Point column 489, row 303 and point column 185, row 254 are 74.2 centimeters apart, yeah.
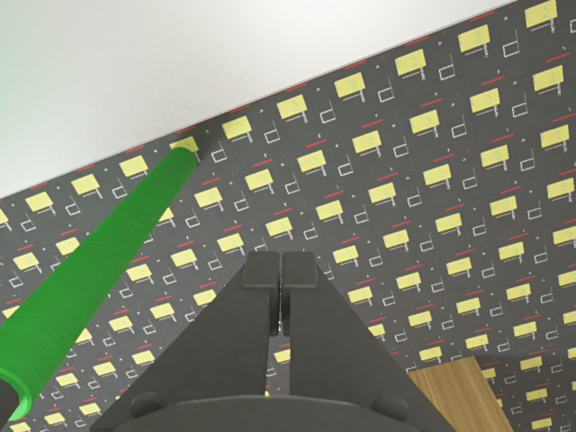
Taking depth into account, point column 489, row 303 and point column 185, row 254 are 74.2 centimeters apart.
